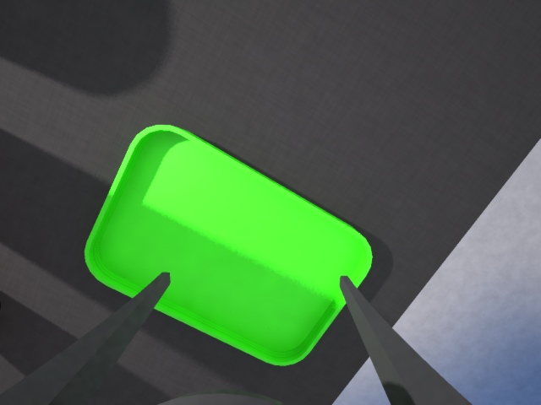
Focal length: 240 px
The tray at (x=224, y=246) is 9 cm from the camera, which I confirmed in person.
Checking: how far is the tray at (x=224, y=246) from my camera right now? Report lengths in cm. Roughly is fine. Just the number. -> 9
